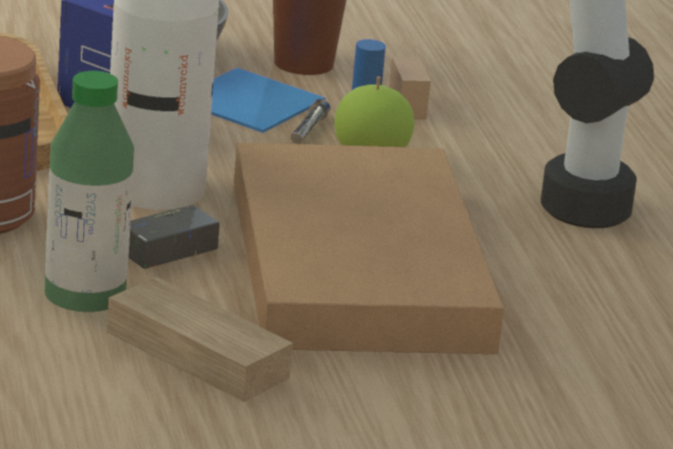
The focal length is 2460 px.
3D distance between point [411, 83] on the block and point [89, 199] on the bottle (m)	0.44
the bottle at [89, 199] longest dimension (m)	0.17
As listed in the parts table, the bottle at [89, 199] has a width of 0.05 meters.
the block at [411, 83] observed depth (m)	1.81
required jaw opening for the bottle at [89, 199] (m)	0.05
